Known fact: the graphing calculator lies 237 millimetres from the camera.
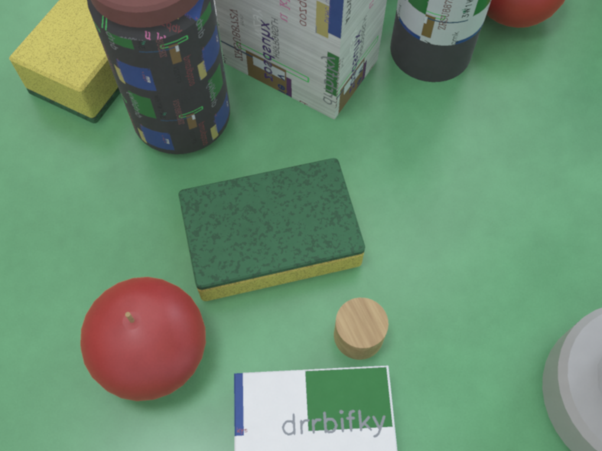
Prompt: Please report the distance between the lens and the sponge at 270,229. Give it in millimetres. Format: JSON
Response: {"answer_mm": 425}

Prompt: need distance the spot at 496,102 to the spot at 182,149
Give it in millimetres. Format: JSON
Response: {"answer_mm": 223}

